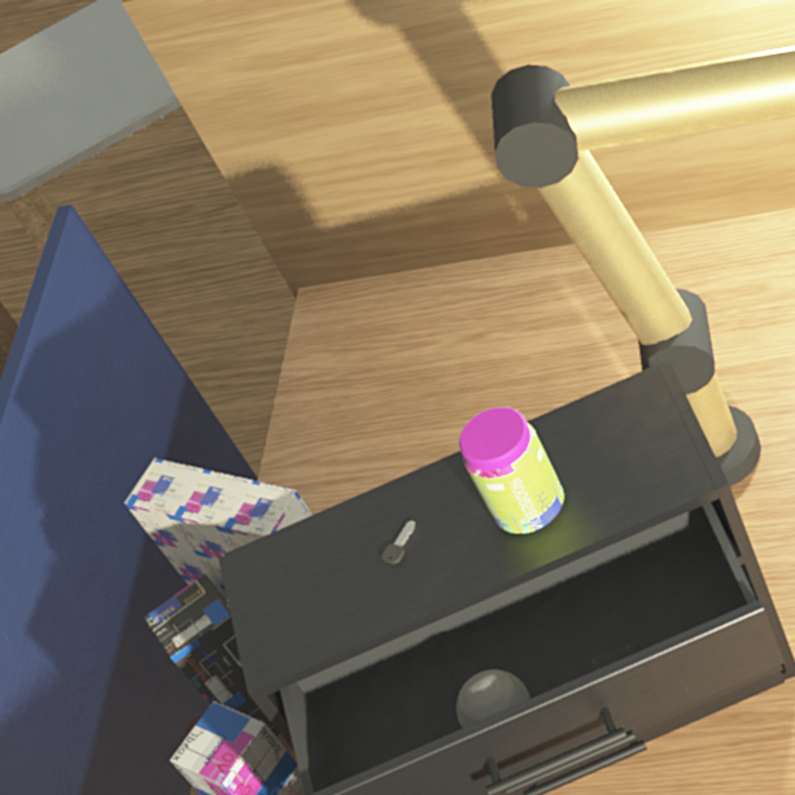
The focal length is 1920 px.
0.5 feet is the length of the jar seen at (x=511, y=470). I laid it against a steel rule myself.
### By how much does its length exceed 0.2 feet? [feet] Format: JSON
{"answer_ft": 0.3}

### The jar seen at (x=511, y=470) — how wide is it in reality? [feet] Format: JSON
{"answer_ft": 0.3}

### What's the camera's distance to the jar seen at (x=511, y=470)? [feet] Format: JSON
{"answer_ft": 7.1}

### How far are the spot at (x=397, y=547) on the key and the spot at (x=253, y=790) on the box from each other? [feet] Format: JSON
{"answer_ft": 1.2}

